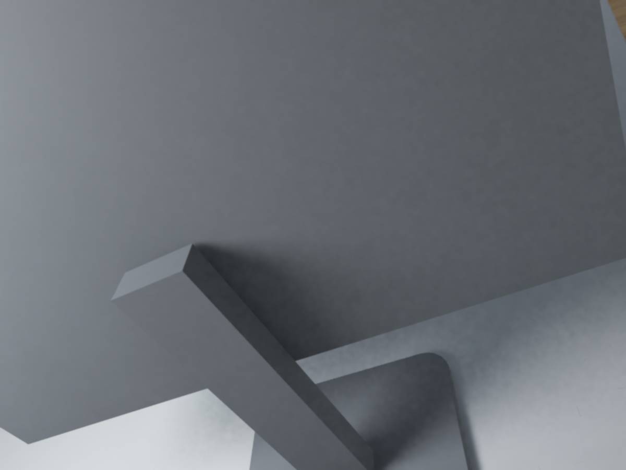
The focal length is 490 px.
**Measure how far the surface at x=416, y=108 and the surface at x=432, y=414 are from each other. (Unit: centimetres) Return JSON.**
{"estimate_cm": 30.4}

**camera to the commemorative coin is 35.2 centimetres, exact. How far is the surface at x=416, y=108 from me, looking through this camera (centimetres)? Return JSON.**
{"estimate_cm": 24.2}

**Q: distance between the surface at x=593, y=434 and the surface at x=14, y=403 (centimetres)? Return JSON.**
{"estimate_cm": 47.5}

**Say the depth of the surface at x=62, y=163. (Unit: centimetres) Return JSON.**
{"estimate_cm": 27}

